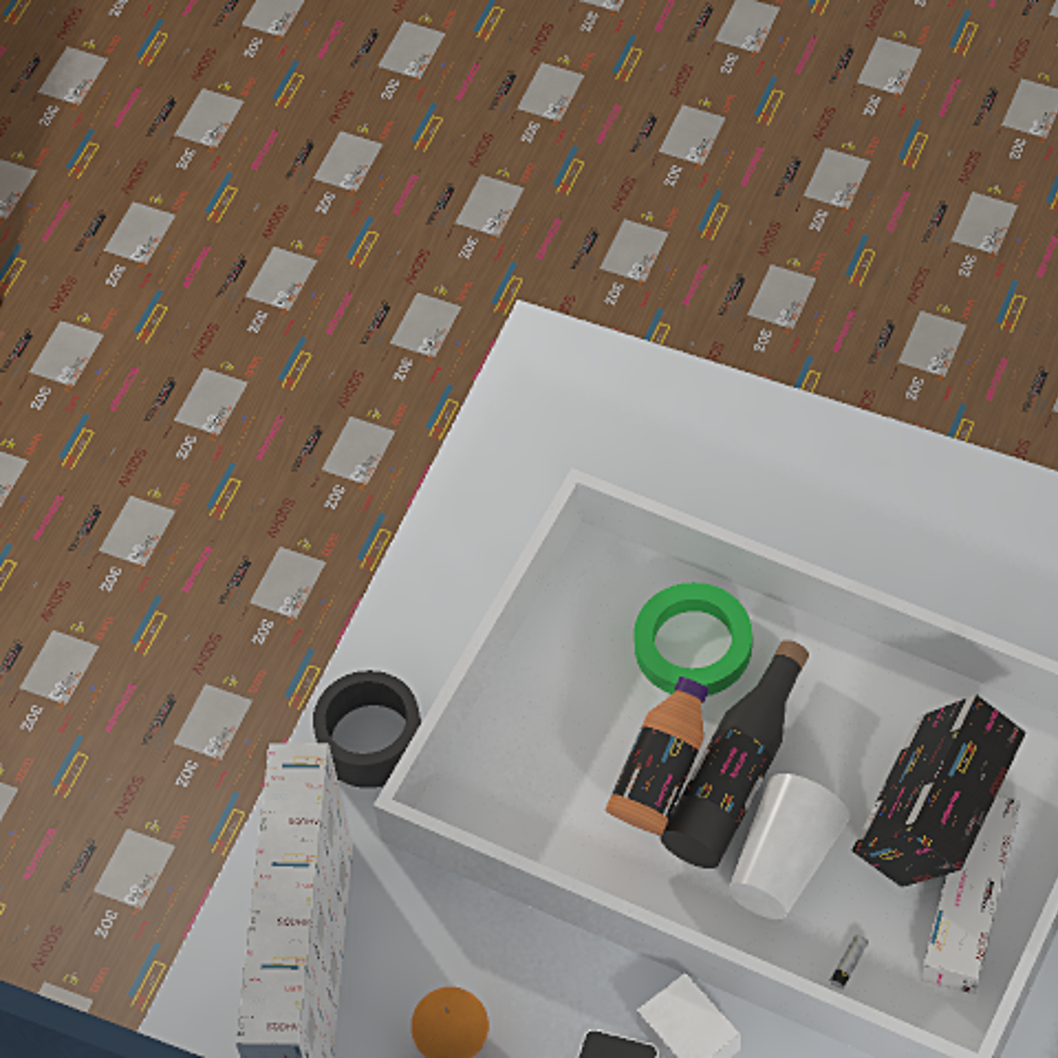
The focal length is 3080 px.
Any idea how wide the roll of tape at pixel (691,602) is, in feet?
about 0.4 ft
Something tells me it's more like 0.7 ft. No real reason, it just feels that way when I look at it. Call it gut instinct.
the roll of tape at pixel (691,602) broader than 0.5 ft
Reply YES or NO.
NO
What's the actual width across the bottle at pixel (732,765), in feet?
about 0.2 ft
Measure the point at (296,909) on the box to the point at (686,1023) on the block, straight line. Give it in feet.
about 1.2 ft
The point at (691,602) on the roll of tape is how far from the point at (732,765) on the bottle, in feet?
about 0.7 ft
